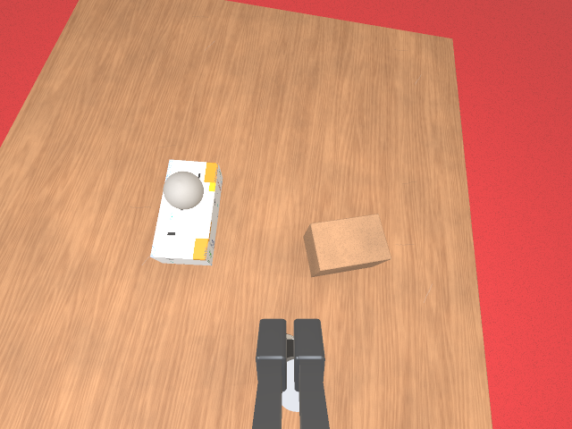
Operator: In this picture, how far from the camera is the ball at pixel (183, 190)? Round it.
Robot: Approx. 0.28 m.
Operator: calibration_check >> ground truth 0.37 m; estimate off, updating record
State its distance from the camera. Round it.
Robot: 0.37 m.
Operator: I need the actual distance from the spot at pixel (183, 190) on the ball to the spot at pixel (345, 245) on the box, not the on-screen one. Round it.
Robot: Approx. 0.23 m.
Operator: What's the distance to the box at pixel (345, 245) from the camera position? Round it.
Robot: Approx. 0.39 m.
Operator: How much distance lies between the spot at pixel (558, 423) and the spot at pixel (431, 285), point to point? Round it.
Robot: Approx. 1.77 m.
